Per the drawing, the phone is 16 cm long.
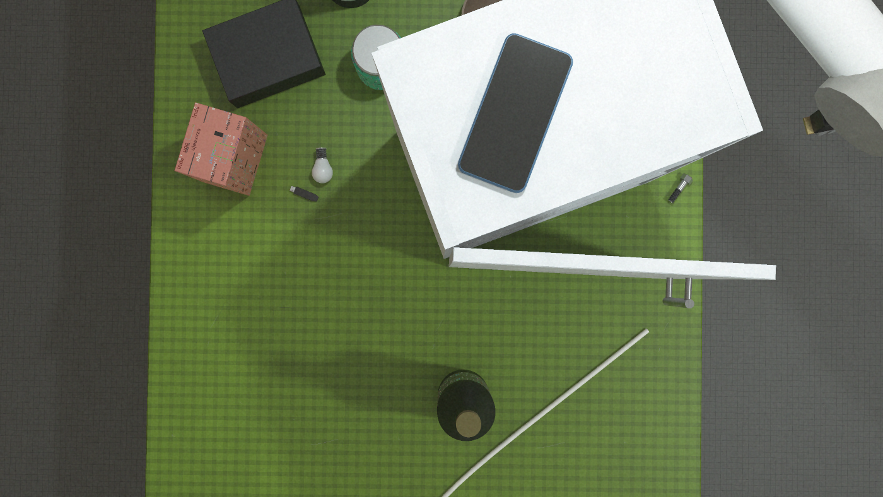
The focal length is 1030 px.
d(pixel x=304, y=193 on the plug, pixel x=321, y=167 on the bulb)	5.8 cm
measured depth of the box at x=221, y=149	152.8 cm
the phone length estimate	16 cm
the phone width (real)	7.7 cm
